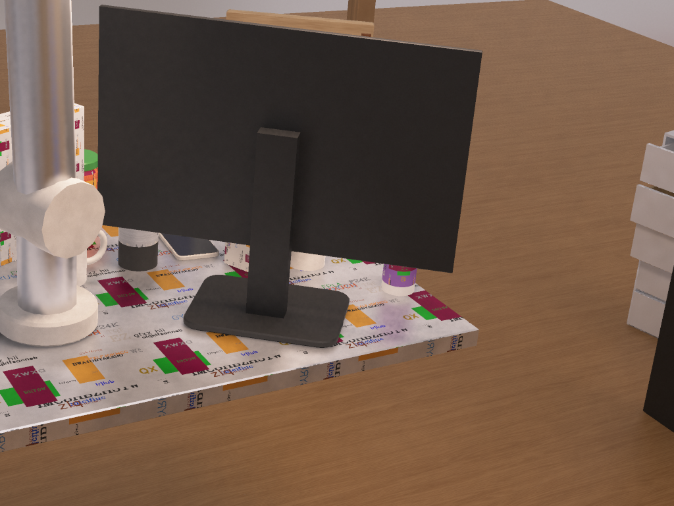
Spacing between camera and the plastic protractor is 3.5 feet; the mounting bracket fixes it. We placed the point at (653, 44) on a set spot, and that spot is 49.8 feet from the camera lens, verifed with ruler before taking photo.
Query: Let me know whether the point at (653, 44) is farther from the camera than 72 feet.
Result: no
